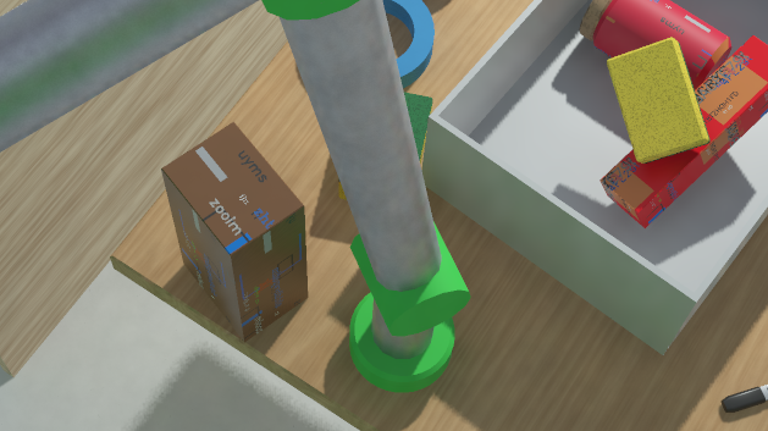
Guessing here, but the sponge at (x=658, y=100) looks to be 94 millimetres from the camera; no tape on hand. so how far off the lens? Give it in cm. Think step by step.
True size ≈ 6.2 cm
Endpoints: (622, 112), (694, 89)
Apparent size = √((694 − 622)² + (112 − 89)²) = 76 px
Focal length ≈ 1360 px
Depth = focal length × true size ÷ apparent size = 1360 × 6.2 ÷ 76 = 110.9 cm
